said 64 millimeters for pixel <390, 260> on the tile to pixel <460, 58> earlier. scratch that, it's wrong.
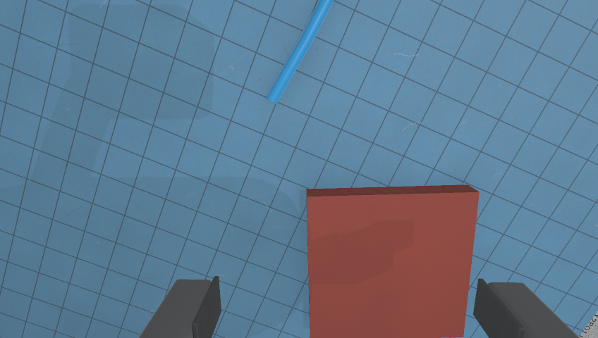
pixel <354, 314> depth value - 153 millimeters
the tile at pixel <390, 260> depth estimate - 146 millimeters
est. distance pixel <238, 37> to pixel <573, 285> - 184 millimeters
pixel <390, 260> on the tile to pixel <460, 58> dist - 86 millimeters
